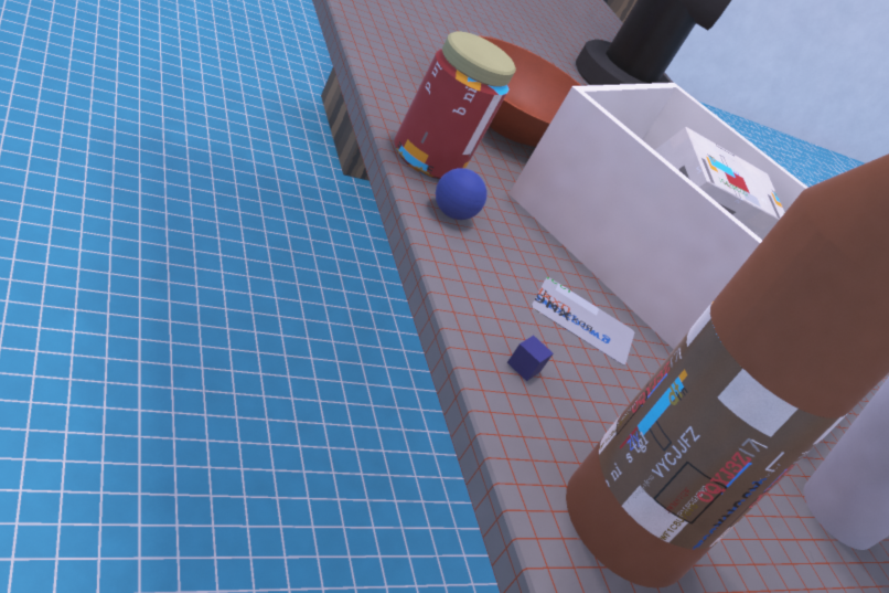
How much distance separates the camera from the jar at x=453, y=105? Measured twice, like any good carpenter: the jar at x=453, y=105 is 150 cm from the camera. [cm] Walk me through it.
Distance ≈ 150.0 cm (as stated)
No estimate is needed, so the answer is 150.0 cm.
